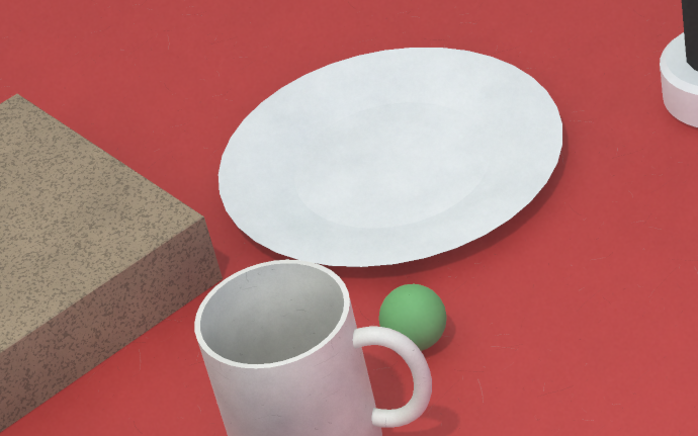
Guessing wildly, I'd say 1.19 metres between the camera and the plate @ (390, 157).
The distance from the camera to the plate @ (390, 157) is 1.29 metres.
